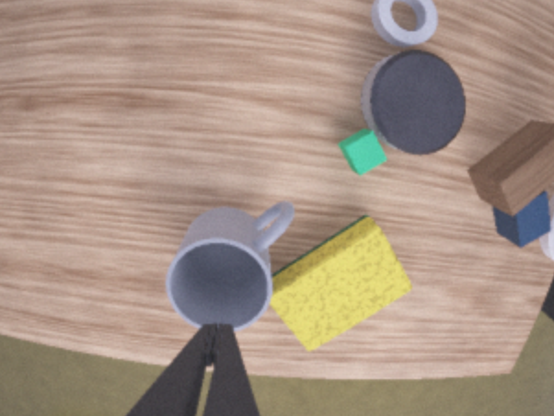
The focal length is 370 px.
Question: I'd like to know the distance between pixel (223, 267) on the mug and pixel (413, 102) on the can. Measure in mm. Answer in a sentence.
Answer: Taking depth into account, pixel (223, 267) on the mug and pixel (413, 102) on the can are 214 millimeters apart.

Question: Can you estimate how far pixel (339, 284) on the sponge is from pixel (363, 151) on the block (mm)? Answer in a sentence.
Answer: The distance from pixel (363, 151) on the block to pixel (339, 284) on the sponge is 111 millimeters.

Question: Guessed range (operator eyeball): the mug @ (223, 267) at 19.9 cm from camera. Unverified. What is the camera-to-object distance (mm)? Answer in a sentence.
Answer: The z-distance from the camera to the mug @ (223, 267) is 327 millimeters.

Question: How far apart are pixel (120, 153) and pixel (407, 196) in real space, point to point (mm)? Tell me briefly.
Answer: The 3D distance between pixel (120, 153) and pixel (407, 196) comes to 256 millimeters.

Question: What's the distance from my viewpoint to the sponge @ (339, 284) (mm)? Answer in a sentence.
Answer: The distance between the lens and the sponge @ (339, 284) is 303 millimeters.

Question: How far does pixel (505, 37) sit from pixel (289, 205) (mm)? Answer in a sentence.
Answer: The vector from pixel (289, 205) to pixel (505, 37) has a length of 268 millimeters.

